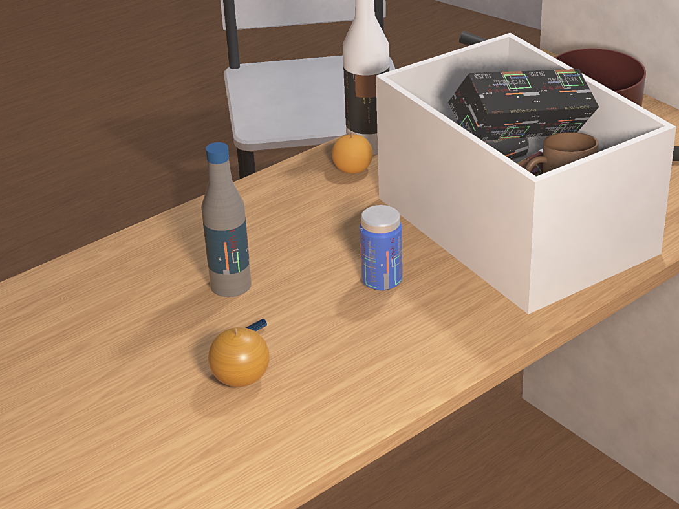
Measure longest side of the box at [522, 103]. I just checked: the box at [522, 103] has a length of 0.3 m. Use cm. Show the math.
Real size = 30.0 cm (as stated)
No estimate is needed, so the answer is 30.0 cm.
